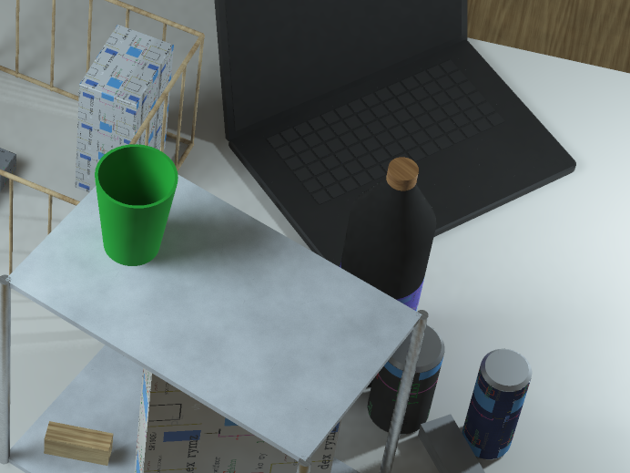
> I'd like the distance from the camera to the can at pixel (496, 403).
2.4 meters
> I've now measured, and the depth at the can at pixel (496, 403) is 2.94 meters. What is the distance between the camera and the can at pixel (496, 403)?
2.94 meters
